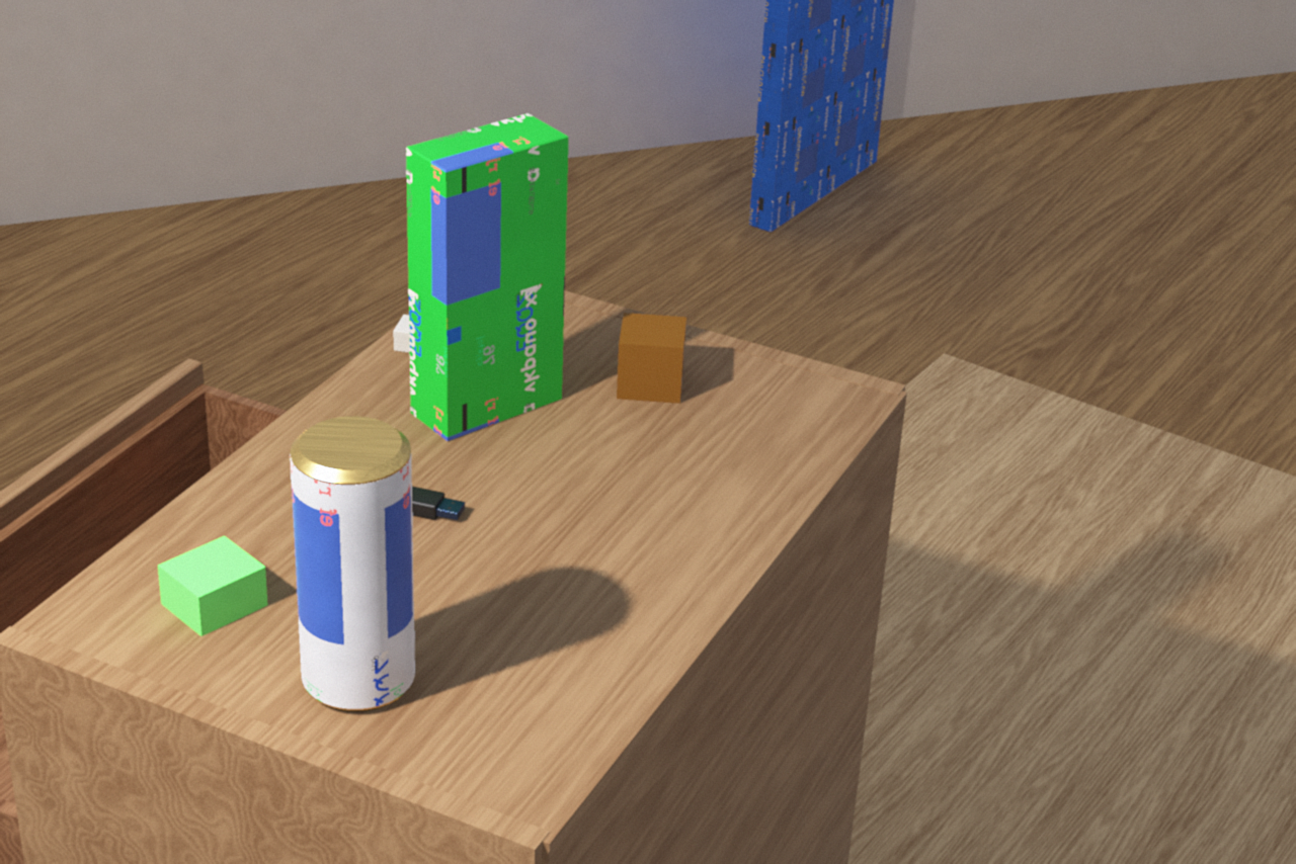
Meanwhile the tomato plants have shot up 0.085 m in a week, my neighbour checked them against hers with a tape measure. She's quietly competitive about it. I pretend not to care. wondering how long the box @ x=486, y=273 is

0.171 m.

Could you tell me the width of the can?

0.052 m.

